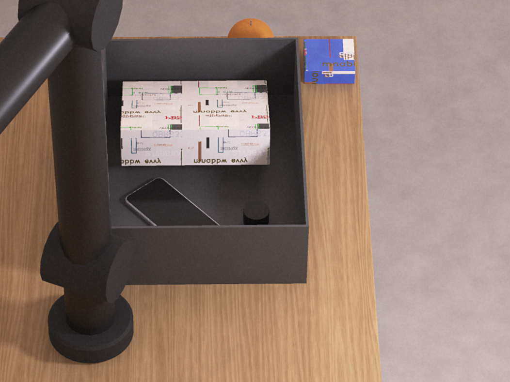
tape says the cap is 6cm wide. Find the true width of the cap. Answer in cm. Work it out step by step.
Physical size = 6.0 cm, as given
Answer: 6.0 cm
